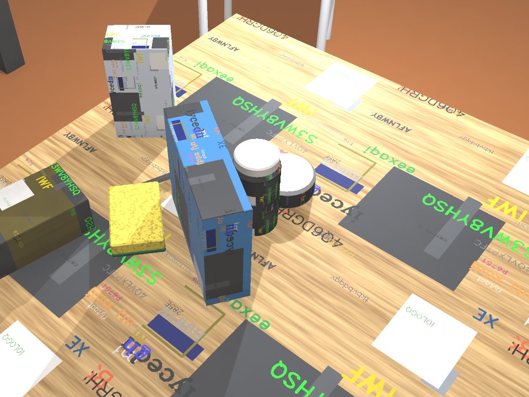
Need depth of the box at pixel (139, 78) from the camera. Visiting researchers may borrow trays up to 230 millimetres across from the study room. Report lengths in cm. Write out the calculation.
True size ≈ 17.5 cm
Edge pixels: (135, 25), (144, 137)
Size in the image = √((144 - 135)² + (137 - 25)²) = 112 px
Focal length ≈ 660 px
Depth = focal length · true size / size in the image = 660 · 17.5 / 112 = 103.1 cm
